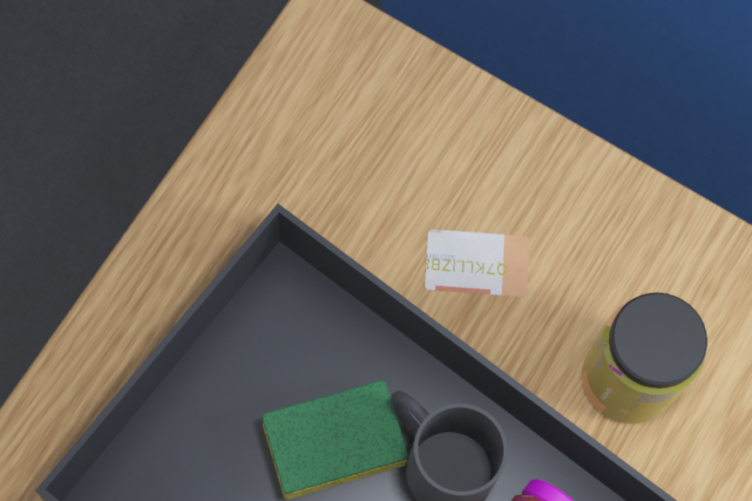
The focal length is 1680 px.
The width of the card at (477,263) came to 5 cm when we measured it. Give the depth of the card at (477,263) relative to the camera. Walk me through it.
Actual span ≈ 5.0 cm, as given
Edge pixels: (475, 293), (479, 233)
Apparent span = √((479 - 475)² + (293 - 233)²) = 60 px
Depth = focal length · actual span / apparent span = 1680 · 5.0 / 60 = 140.0 cm
